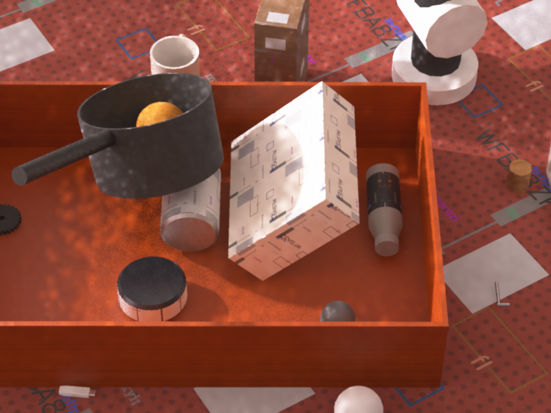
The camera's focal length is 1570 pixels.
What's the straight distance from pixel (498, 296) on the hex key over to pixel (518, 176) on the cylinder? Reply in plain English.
A straight line from pixel (498, 296) on the hex key to pixel (518, 176) on the cylinder would be 0.18 m long.

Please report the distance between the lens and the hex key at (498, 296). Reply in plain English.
The hex key at (498, 296) sits 1.96 m from the camera.

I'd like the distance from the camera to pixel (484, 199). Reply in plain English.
The camera sees pixel (484, 199) at a depth of 2.07 m.

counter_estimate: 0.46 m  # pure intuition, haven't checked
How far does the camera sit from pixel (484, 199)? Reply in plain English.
In camera coordinates, pixel (484, 199) has a depth of 2.07 m.

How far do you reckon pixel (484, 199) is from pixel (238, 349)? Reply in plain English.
The segment joining pixel (484, 199) and pixel (238, 349) has a length of 0.45 m.

